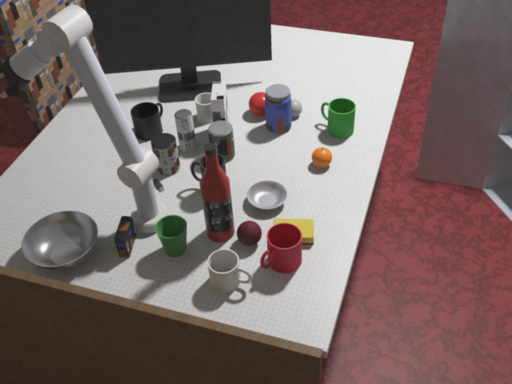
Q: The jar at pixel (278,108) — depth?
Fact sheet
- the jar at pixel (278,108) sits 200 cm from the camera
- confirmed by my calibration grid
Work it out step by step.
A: Depth ~ 200.0 cm (your figure)
So the depth is 200.0 cm.
